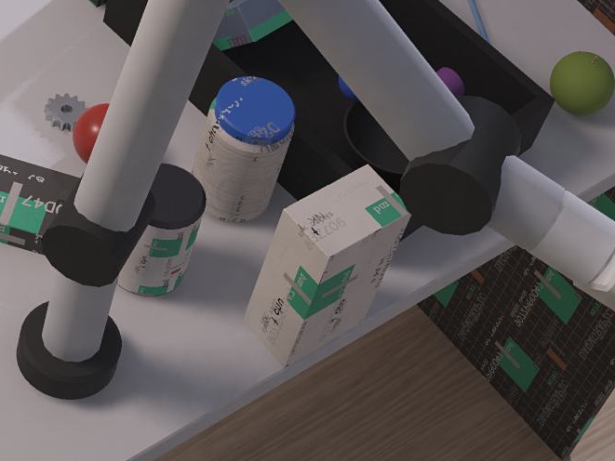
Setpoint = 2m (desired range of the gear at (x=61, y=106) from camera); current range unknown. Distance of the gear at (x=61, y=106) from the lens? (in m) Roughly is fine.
1.8m
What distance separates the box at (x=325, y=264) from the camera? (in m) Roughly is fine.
1.6m
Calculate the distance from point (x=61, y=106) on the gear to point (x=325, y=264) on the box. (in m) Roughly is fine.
0.4m
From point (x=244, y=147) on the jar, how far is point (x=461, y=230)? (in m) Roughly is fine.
0.4m
